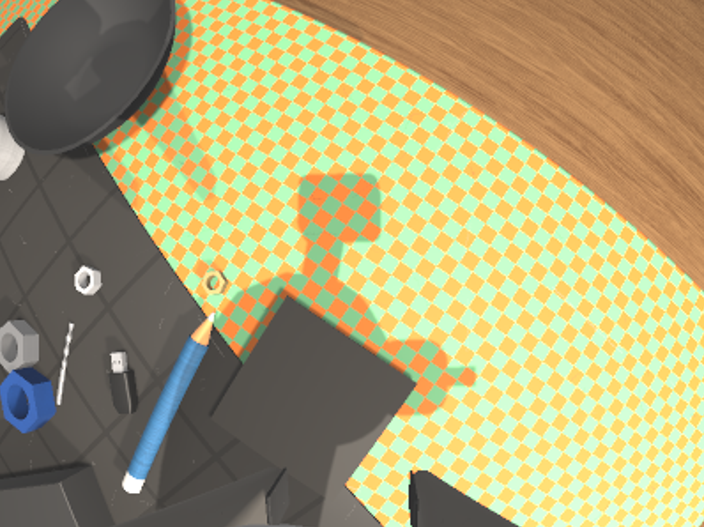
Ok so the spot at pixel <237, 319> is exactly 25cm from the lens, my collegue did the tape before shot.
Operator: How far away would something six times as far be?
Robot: That comes to 150cm.
